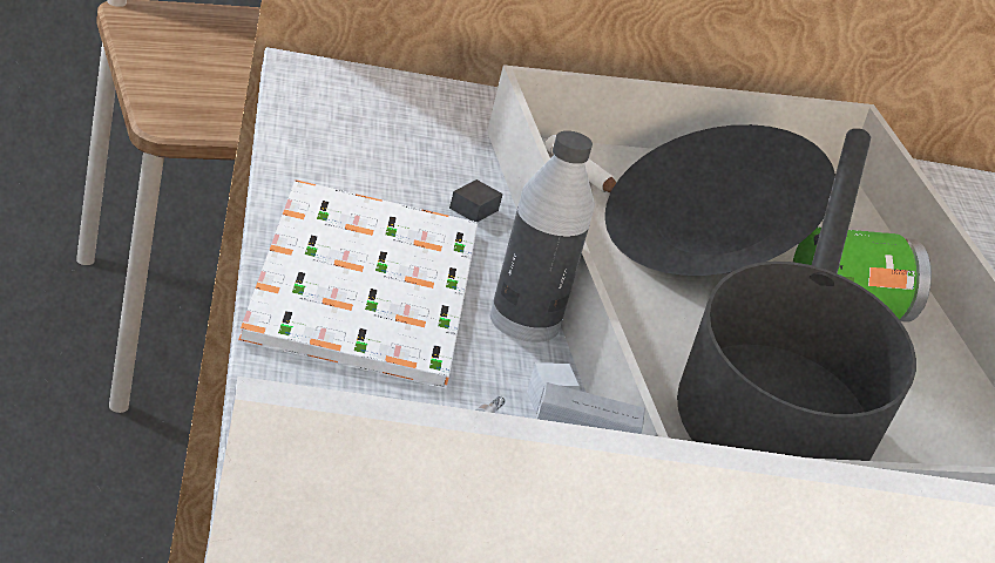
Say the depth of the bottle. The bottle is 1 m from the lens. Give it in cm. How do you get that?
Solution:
Distance ~ 100.0 cm (as stated)
No estimate is needed, so the answer is 100.0 cm.
